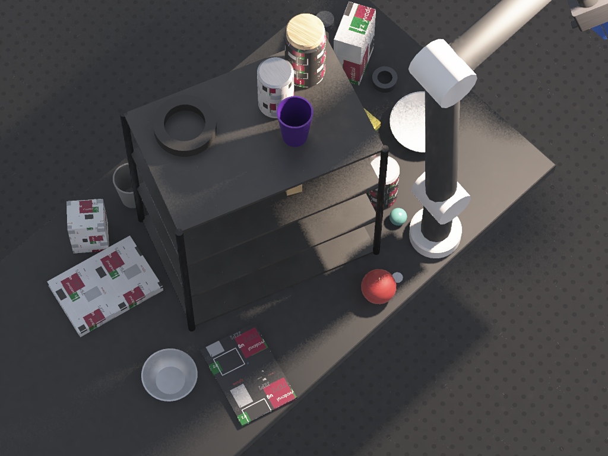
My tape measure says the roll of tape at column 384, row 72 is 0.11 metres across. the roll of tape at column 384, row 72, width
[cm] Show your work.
Physical size = 11.0 cm (from the question)
There's nothing to calculate: the width is 11.0 cm.
